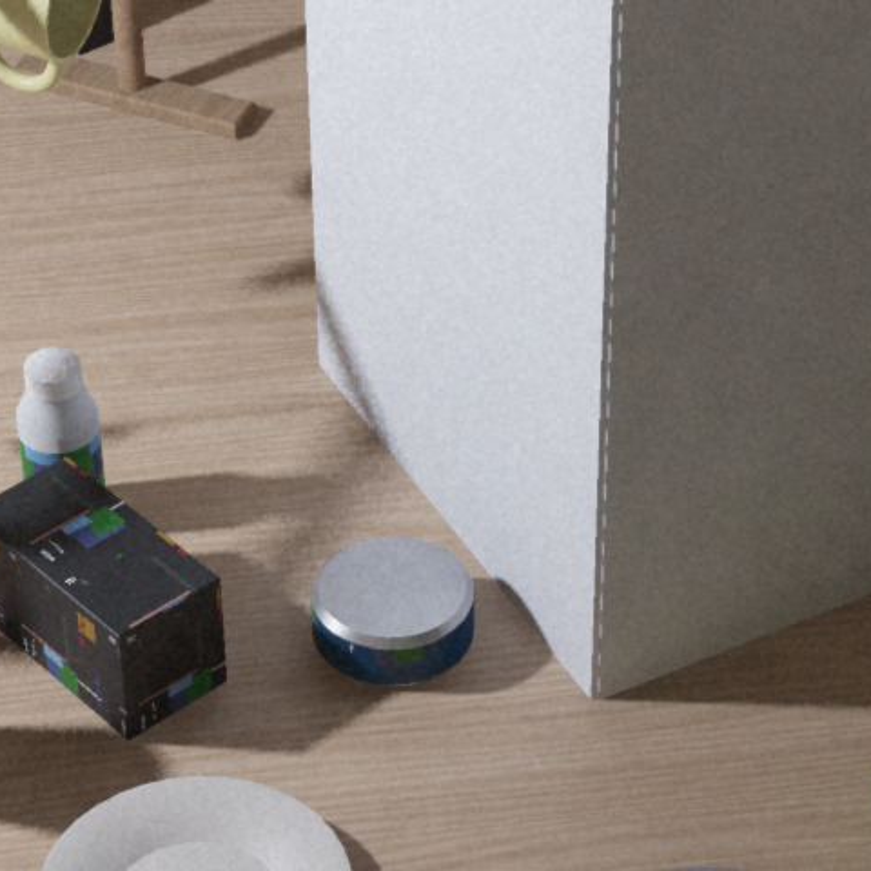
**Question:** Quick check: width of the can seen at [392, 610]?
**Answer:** 0.08m or so.

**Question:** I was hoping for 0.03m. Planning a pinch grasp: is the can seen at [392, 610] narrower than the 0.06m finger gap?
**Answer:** No

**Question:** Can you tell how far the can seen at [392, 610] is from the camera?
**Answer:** About 1.76m from the camera.

